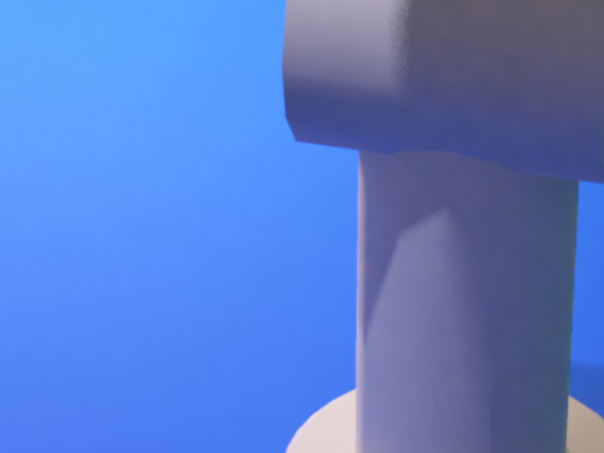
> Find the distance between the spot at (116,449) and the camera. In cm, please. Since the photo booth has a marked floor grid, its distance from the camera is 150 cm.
150
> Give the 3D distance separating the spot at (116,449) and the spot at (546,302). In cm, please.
23.8
